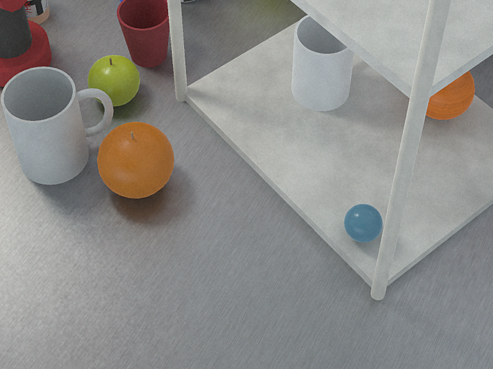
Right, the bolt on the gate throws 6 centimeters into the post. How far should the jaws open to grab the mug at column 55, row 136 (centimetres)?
11 cm
